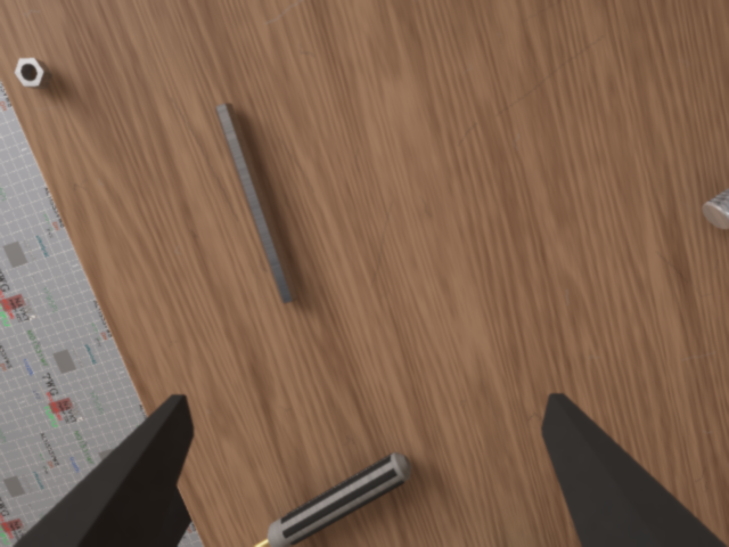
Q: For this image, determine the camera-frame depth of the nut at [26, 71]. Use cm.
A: Around 17 centimetres.
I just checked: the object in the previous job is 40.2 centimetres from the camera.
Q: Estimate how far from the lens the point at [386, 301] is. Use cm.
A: Looks like 18.4 centimetres.
